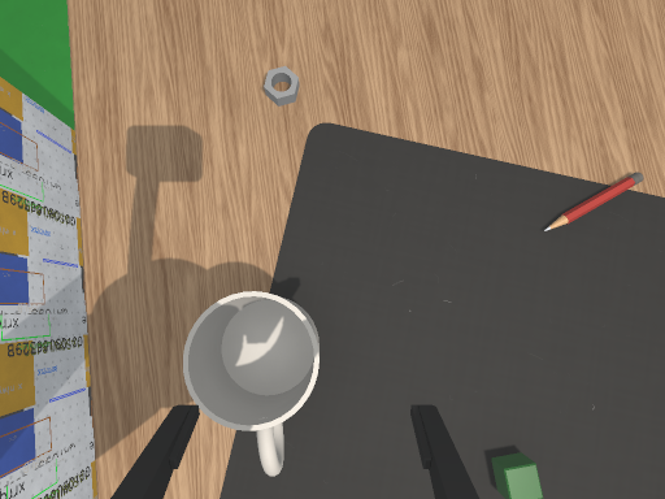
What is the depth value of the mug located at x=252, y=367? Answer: 316 millimetres
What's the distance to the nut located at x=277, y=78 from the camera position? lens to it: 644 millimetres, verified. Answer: 644 millimetres
